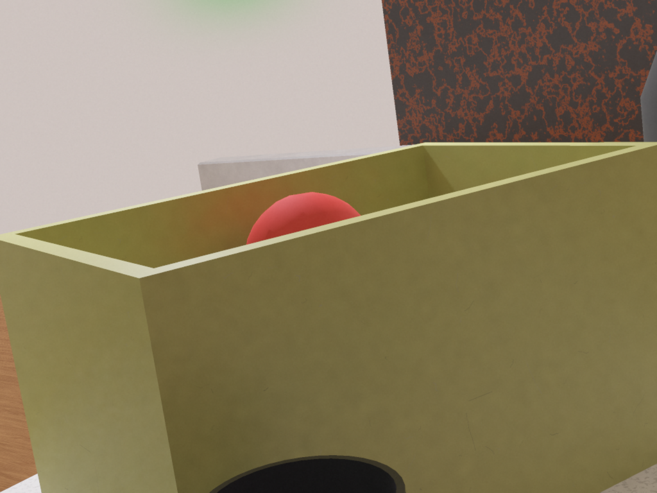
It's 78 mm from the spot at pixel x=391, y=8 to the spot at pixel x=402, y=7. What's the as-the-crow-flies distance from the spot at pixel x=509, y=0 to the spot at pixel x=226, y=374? 3912 mm.
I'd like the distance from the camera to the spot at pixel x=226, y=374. 309 mm.
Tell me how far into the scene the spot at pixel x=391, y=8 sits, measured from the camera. 4615 mm.
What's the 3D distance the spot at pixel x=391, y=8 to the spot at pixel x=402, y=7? 78 mm.
